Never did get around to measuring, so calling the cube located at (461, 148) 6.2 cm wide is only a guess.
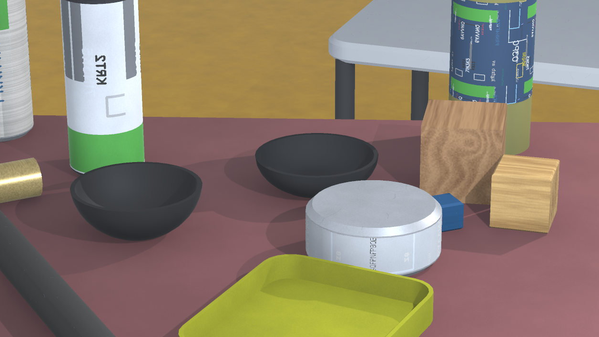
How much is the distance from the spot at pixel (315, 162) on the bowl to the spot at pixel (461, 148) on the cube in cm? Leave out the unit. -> 11.7
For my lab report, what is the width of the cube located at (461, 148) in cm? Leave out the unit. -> 5.6
